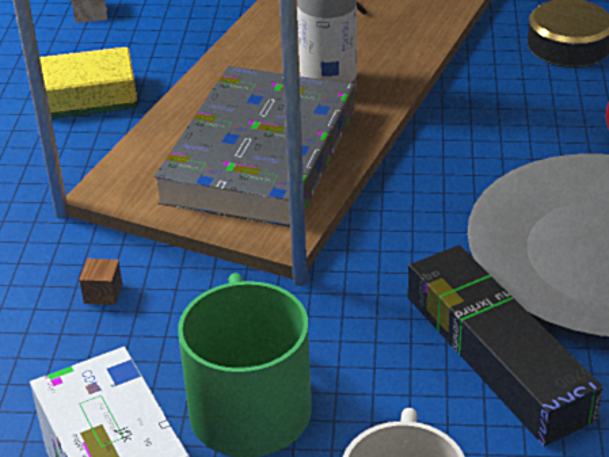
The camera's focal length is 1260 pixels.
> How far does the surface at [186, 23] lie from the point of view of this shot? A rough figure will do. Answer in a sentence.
The distance from the camera to the surface at [186, 23] is 133 centimeters.
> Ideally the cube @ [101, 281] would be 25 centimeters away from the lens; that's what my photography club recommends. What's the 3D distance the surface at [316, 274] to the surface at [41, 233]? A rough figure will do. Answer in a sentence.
Measured in 3D, the distance from the surface at [316, 274] to the surface at [41, 233] is 24 centimeters.
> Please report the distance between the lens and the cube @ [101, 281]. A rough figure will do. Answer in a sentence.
The depth of the cube @ [101, 281] is 98 centimeters.
